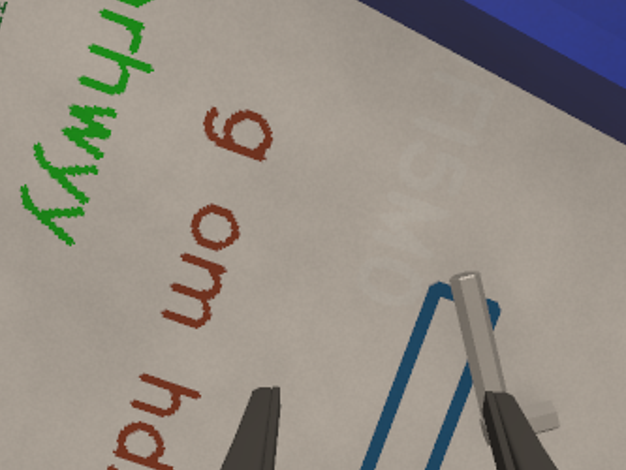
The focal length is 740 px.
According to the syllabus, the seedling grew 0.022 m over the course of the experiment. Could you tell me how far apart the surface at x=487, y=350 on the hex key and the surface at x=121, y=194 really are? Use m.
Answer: 0.087 m
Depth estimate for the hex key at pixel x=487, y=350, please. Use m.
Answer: 0.161 m
